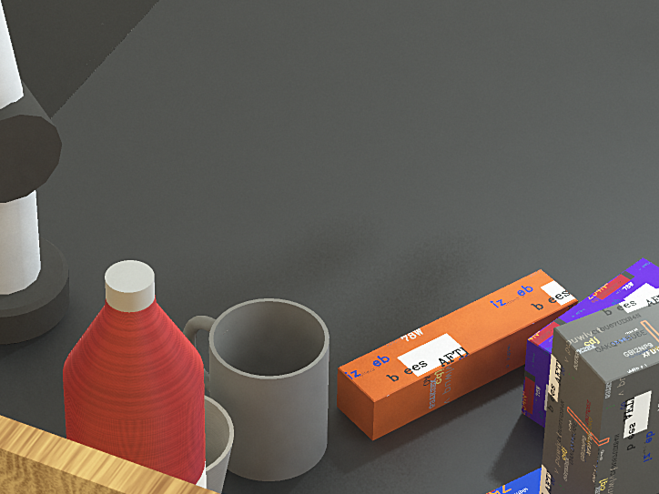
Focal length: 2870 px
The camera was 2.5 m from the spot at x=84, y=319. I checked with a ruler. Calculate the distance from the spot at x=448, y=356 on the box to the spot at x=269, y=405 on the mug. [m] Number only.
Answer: 0.2
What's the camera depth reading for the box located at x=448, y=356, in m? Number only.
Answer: 2.4
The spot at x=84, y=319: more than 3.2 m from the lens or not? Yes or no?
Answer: No.
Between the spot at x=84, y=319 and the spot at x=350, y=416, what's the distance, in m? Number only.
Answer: 0.3
